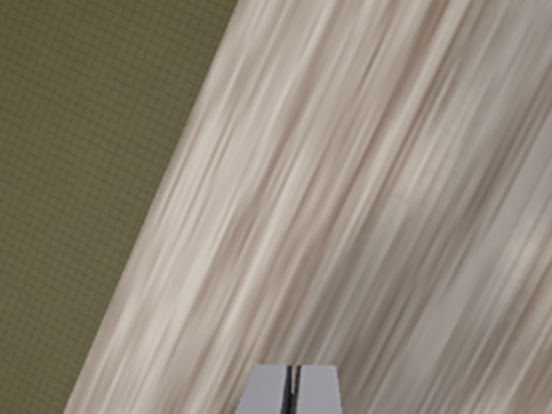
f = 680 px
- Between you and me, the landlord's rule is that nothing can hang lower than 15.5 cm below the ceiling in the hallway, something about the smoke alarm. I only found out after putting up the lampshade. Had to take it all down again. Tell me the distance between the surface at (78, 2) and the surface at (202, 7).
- 23.1 cm
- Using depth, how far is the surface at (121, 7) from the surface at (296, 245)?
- 113 cm
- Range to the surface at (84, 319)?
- 127.3 cm
